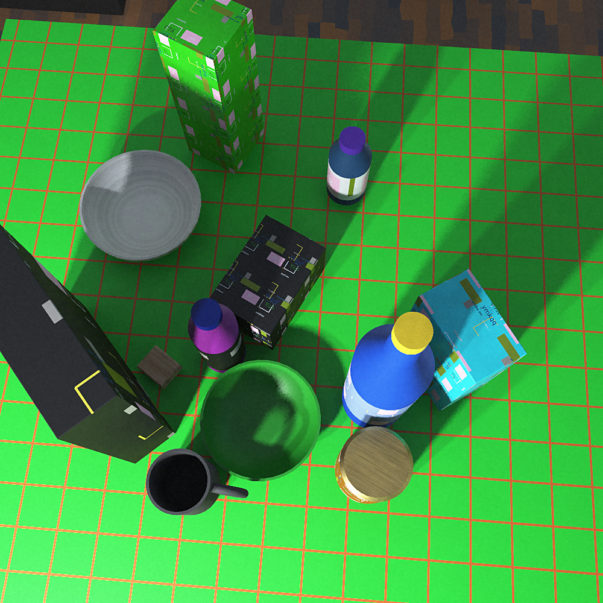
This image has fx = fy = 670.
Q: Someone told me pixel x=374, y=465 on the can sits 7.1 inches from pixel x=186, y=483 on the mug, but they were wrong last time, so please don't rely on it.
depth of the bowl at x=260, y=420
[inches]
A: 30.9
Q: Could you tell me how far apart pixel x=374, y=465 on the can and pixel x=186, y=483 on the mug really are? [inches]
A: 9.1
